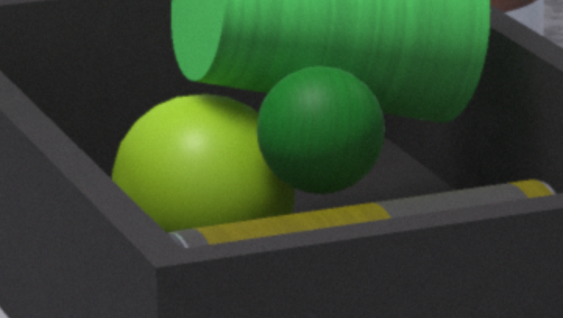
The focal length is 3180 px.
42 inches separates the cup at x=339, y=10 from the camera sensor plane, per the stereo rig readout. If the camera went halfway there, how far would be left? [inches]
21 inches
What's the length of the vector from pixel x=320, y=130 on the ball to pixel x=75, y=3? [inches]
7 inches
